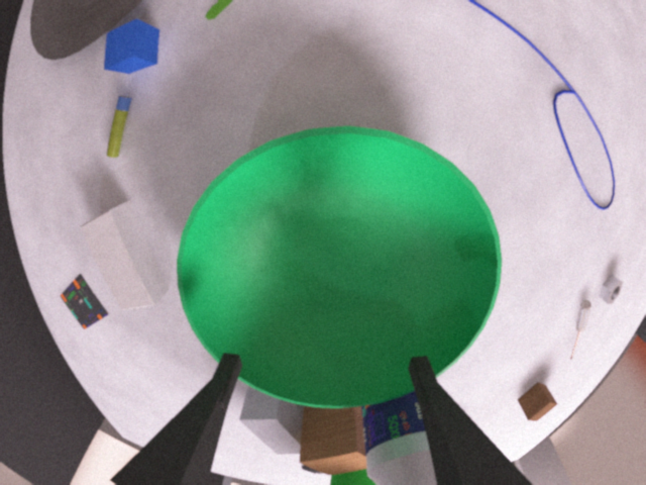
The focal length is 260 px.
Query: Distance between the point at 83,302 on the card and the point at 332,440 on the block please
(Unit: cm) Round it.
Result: 30 centimetres
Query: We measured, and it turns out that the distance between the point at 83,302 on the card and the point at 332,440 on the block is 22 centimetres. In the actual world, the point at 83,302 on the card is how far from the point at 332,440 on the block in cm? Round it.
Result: 22 centimetres
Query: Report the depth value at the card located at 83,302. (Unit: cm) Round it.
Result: 15 centimetres
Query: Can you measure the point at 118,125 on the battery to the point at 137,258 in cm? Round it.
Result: 7 centimetres
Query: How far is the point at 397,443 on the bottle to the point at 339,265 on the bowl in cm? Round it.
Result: 9 centimetres
